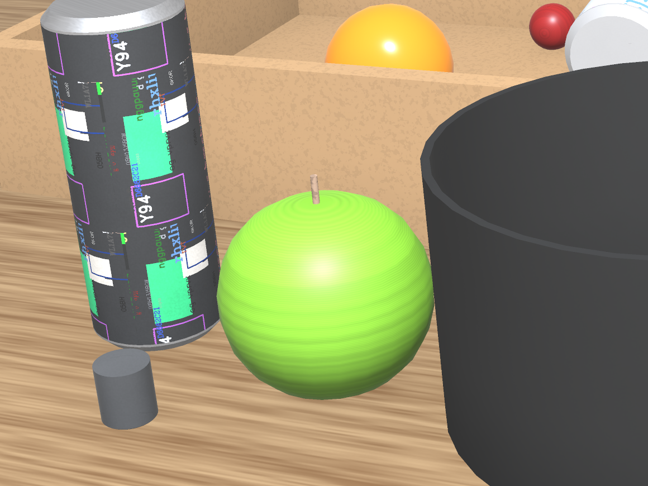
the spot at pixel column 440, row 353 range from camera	523 millimeters
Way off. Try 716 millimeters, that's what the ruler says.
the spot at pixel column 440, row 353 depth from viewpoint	716 millimeters
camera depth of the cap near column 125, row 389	754 millimeters
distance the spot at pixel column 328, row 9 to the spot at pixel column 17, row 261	487 millimeters
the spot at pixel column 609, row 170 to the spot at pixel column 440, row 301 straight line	162 millimeters
